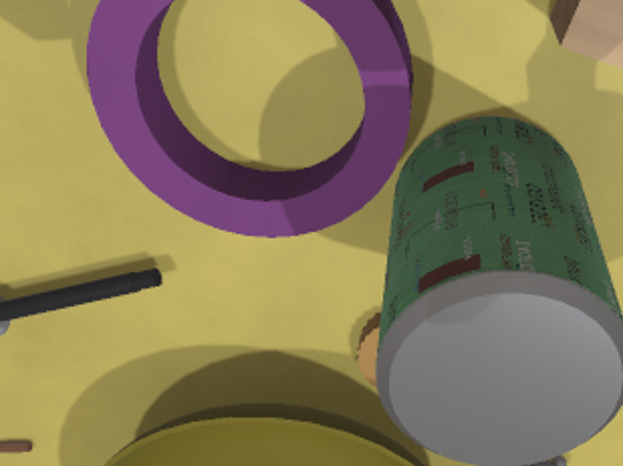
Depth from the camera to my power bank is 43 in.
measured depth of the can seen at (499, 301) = 8 in
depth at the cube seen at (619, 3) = 9 in
